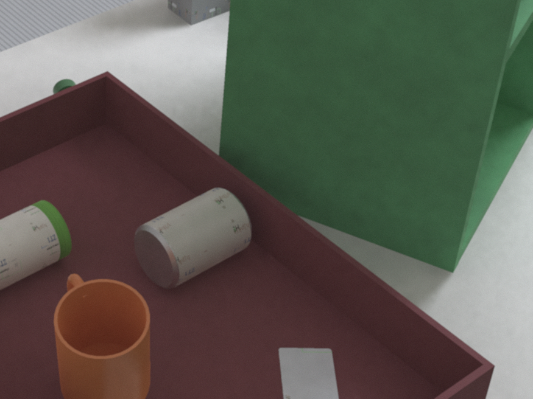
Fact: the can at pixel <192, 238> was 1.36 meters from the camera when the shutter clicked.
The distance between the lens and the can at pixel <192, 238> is 1.36 meters.
